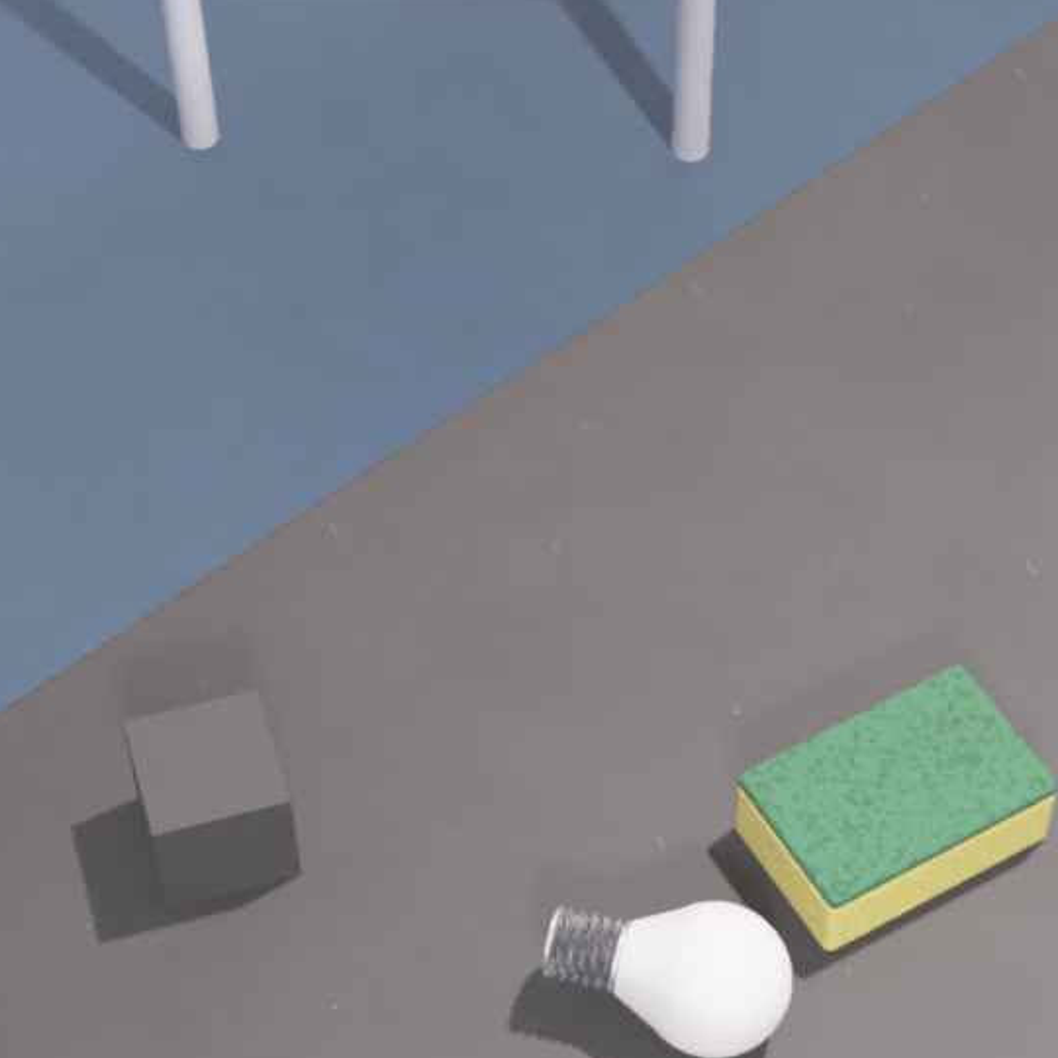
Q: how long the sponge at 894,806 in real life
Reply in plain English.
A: The true length of the sponge at 894,806, not its pixel size, is 0.101 m.
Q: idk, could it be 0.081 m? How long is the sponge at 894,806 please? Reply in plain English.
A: The longest visible dimension of the sponge at 894,806 is 0.101 m.
